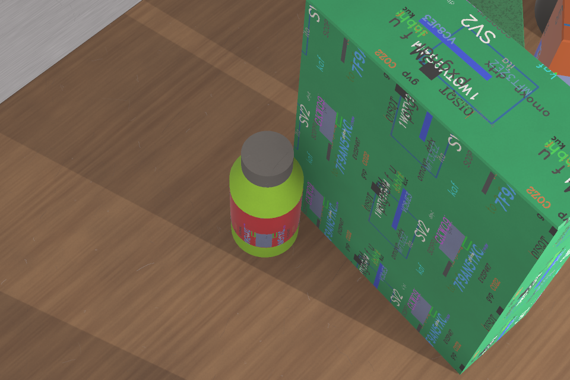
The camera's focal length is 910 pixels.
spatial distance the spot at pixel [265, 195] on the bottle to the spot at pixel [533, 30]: 283 millimeters.
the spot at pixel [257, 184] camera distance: 520 millimeters.
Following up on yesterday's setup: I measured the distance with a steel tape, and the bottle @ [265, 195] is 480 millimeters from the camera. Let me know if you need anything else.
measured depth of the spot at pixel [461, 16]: 394 millimeters.
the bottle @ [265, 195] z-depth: 480 millimeters.
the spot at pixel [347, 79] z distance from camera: 409 millimeters.
